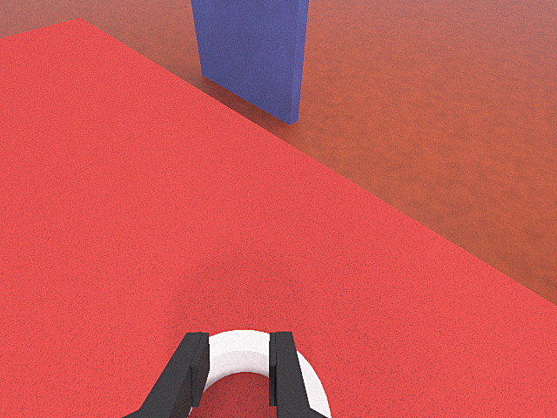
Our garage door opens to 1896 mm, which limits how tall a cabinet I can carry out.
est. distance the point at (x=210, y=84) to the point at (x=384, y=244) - 1873 mm.
